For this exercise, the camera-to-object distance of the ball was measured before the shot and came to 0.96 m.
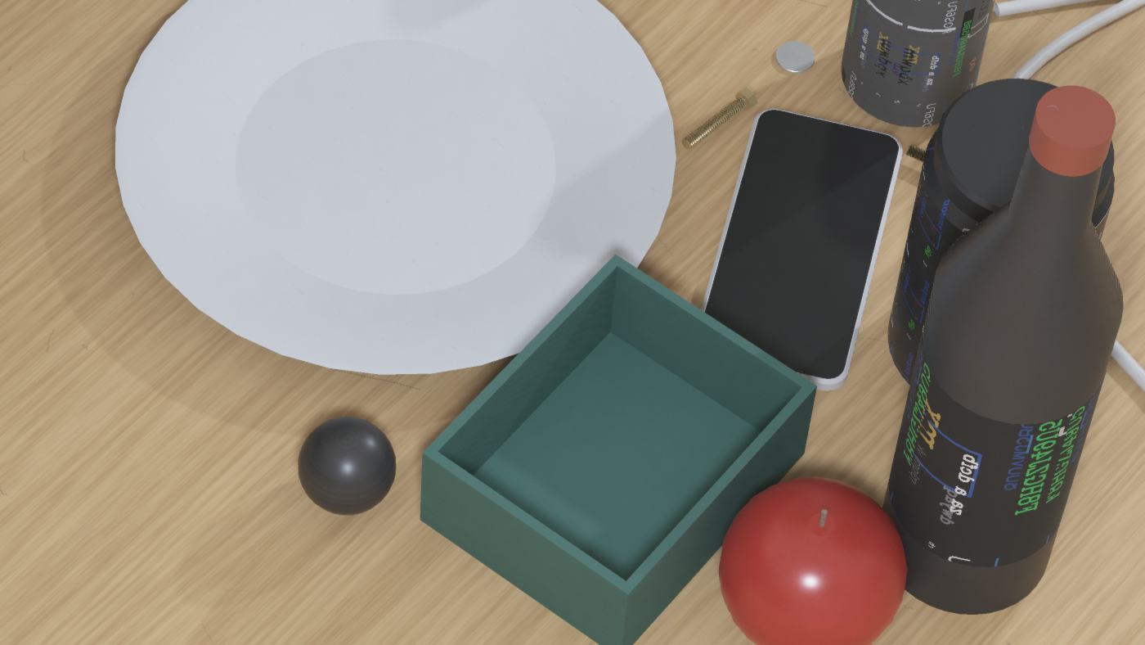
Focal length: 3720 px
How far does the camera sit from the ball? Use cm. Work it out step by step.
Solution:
Distance from the camera ≈ 96.0 cm (your figure)
There's nothing to calculate: the depth is 96.0 cm.
